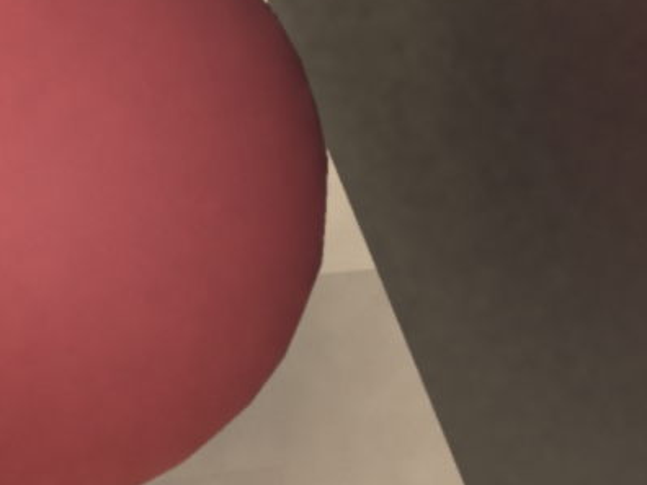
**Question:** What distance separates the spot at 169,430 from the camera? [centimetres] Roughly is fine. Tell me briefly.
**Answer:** Maybe 34 cm.

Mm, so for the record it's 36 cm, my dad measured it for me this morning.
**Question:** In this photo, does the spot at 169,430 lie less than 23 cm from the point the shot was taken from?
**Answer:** No.

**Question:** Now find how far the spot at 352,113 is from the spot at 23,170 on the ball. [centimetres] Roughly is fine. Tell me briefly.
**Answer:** It comes to 7 cm.

